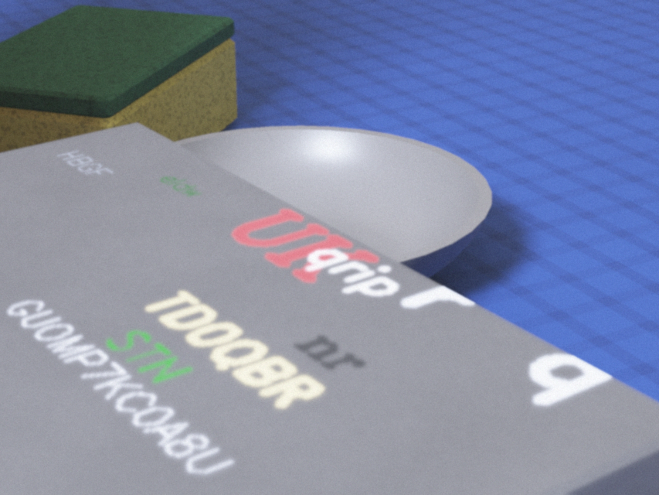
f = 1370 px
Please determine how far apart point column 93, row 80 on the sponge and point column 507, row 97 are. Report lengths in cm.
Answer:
roughly 15.8 cm
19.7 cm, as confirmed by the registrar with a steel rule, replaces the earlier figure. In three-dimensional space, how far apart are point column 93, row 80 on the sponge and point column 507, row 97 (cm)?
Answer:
19.7 cm
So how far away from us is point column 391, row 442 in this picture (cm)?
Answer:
roughly 18.3 cm
